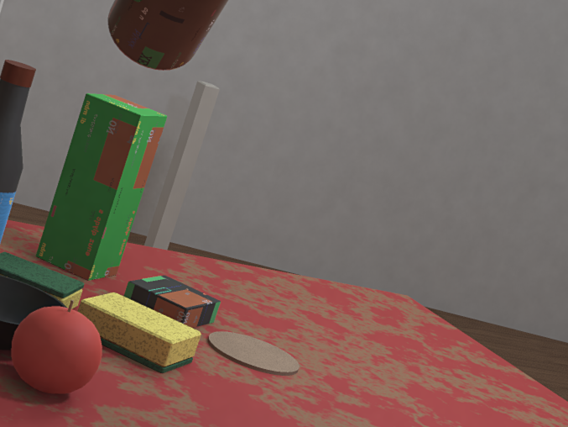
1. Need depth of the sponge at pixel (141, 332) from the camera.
approx. 49.8 inches
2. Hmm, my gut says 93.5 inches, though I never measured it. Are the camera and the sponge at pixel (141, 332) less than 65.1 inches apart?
yes
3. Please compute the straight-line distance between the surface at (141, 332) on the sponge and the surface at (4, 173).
approx. 7.7 inches
